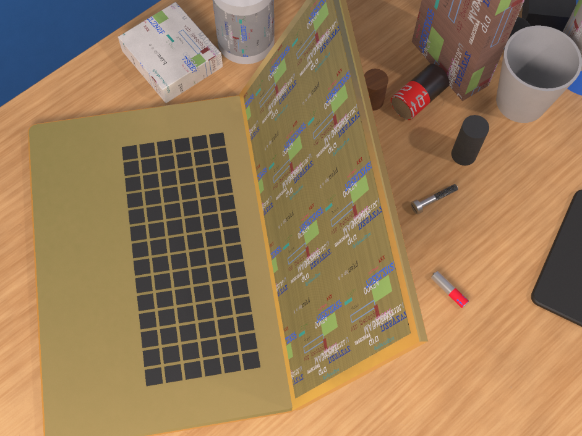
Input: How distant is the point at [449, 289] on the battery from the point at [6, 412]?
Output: 45.1 cm
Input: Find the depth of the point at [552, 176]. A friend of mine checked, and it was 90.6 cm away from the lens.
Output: 90.6 cm
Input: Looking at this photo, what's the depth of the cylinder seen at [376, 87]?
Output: 89.8 cm
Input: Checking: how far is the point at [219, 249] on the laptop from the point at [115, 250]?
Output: 10.7 cm
